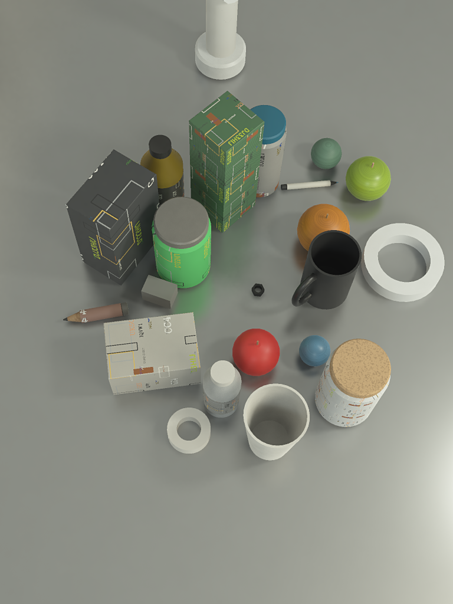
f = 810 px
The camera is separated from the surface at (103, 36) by 1348mm.
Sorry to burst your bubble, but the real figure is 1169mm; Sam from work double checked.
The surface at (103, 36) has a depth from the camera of 1169mm.
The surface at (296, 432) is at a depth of 888mm.
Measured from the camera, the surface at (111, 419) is 940mm away.
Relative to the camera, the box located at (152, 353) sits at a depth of 911mm.
